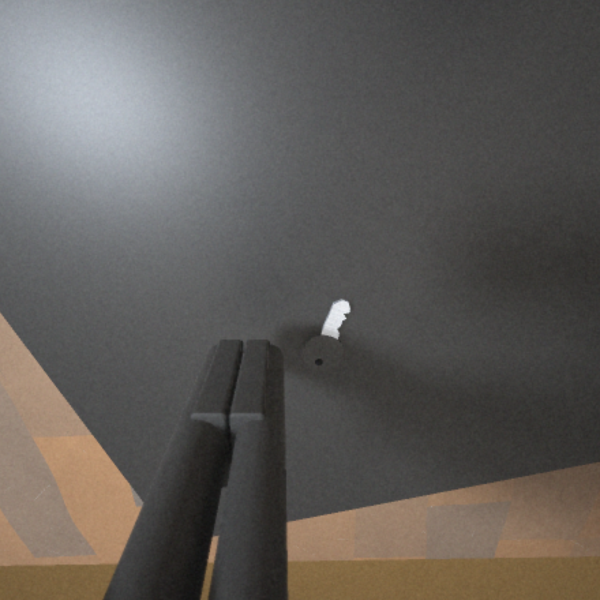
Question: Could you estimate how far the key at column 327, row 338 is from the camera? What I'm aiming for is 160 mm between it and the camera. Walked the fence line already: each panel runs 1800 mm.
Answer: Somewhere near 141 mm.

